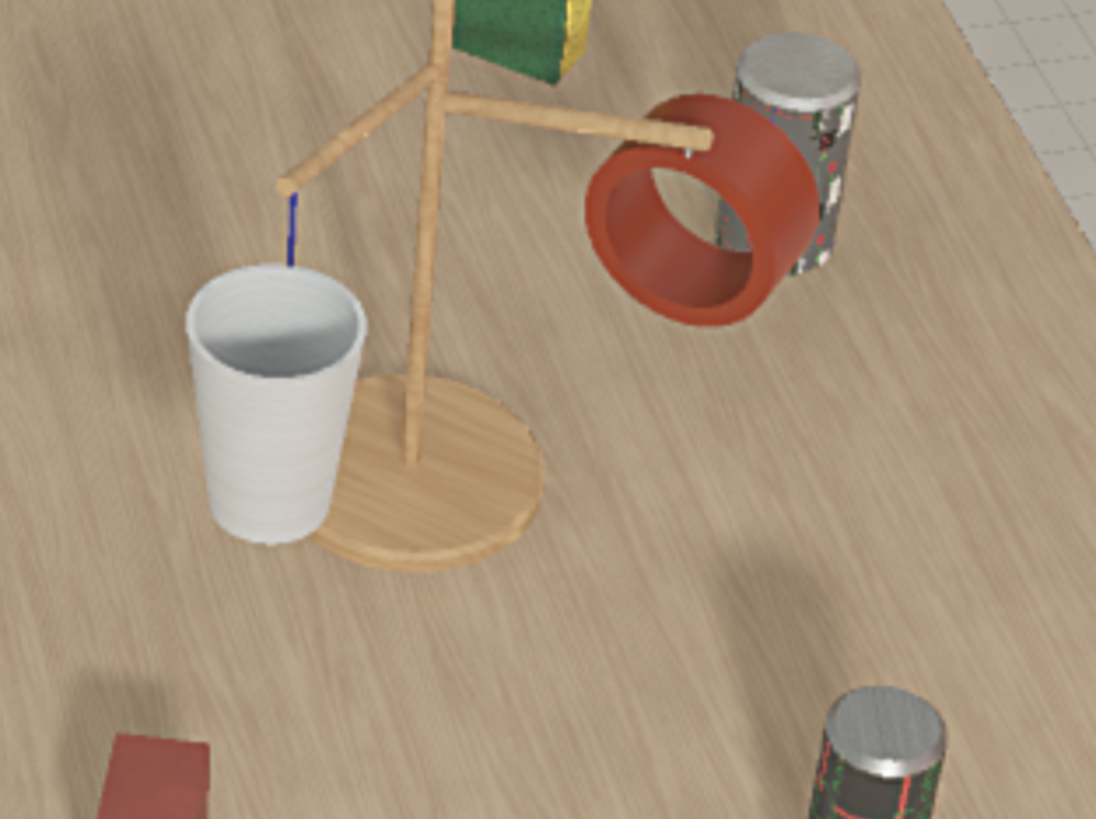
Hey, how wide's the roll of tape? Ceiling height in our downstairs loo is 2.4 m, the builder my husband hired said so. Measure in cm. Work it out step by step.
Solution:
Distance ≈ 179.0 cm
Edge pixels: (627, 292), (780, 128)
Apparent span = √((780 - 627)² + (292 - 128)²) = 224 px
Focal length ≈ 3880 px
Real span = distance · apparent span / focal length = 179.0 · 224 / 3880 = 10.3 cm
